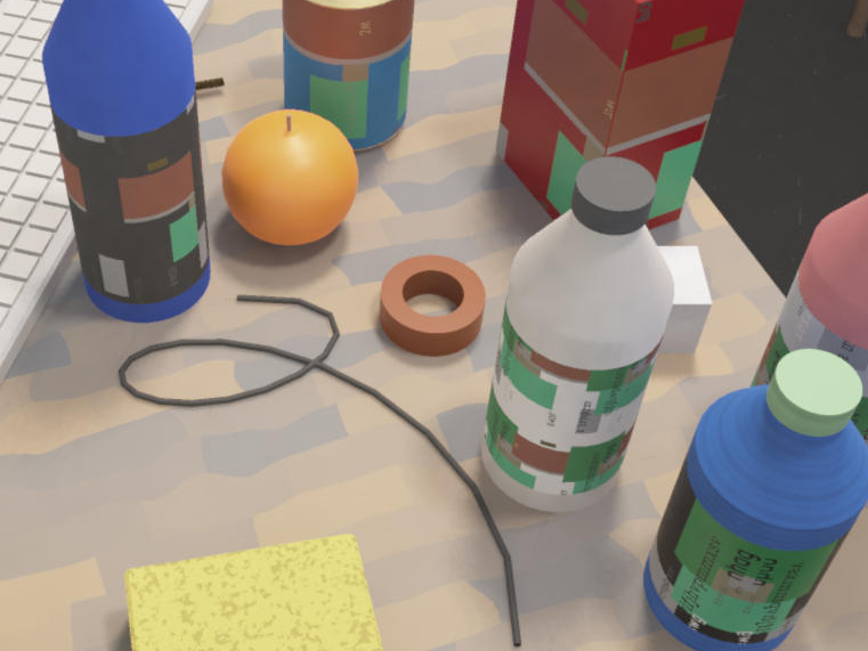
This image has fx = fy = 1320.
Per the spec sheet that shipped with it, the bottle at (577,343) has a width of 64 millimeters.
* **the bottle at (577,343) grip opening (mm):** 64
